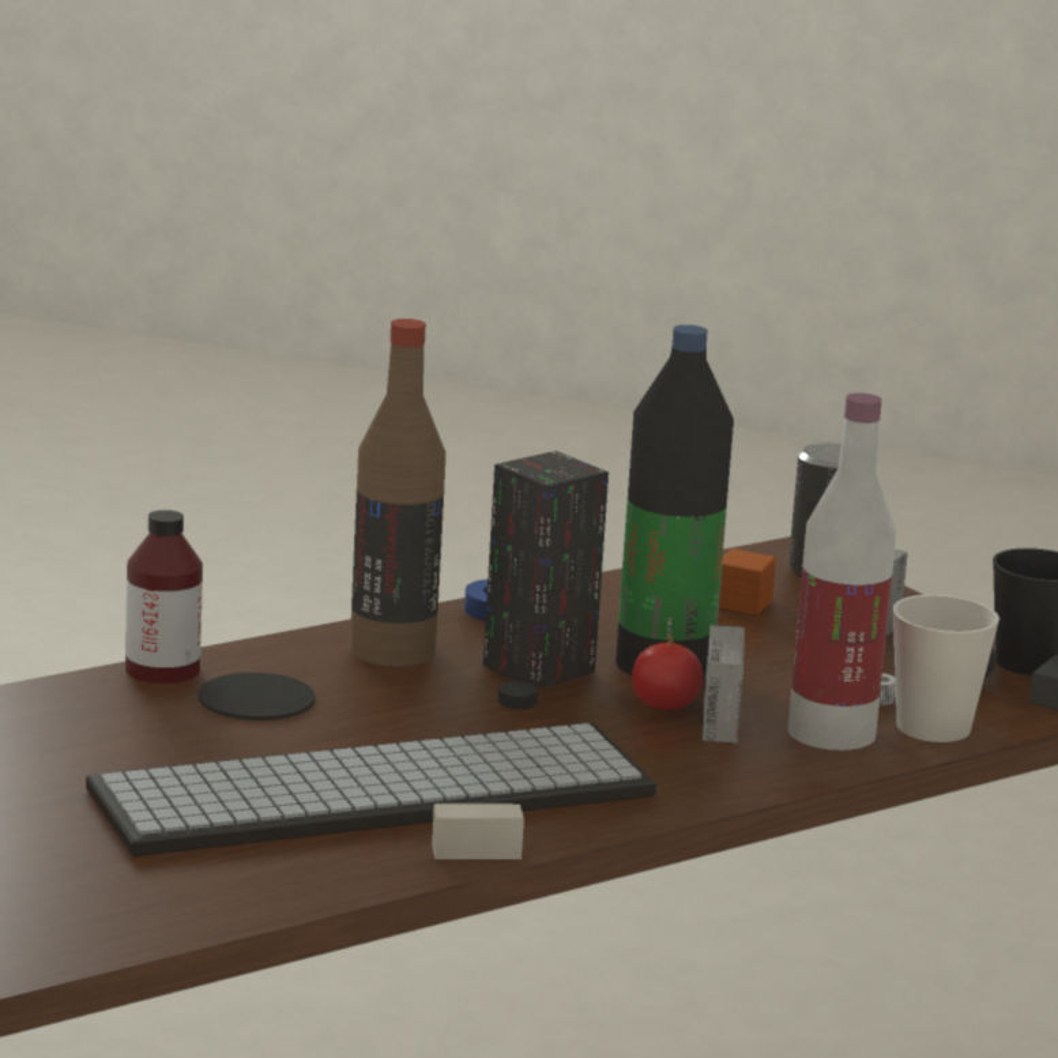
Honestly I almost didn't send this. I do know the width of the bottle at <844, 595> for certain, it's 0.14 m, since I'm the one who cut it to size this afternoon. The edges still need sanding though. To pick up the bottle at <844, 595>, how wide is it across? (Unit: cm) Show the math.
Real size = 14.0 cm (your figure)
So the width is 14.0 cm.
